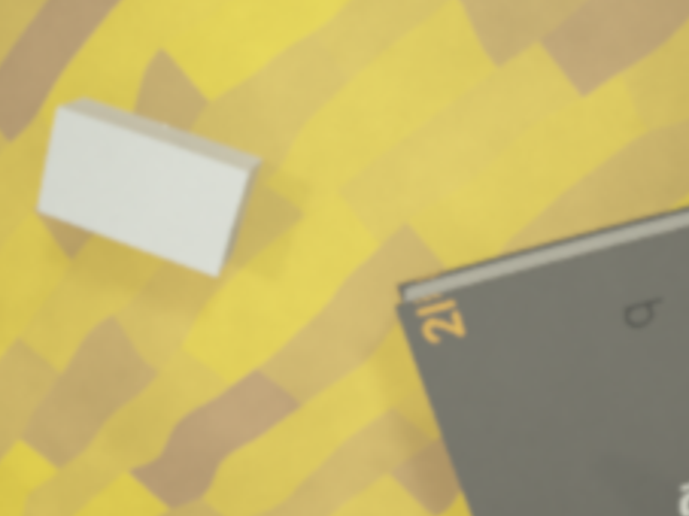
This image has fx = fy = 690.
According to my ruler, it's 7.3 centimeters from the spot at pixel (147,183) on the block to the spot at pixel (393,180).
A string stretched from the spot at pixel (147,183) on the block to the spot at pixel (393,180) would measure 7.3 centimeters.
